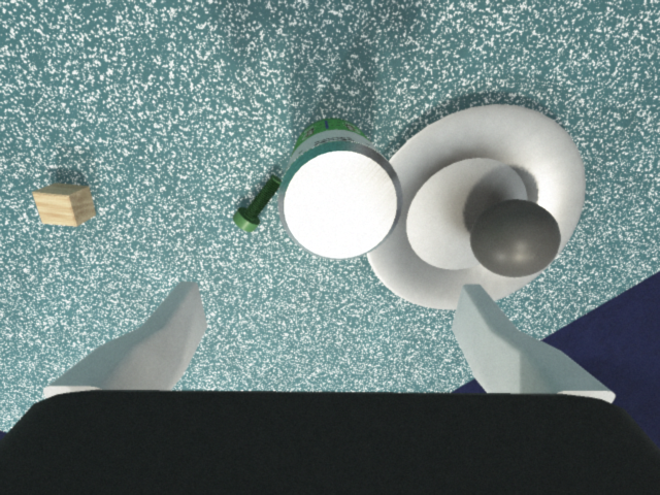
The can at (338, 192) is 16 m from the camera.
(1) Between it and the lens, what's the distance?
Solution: Roughly 16cm. The 16 m figure must have the wrong number or unit.
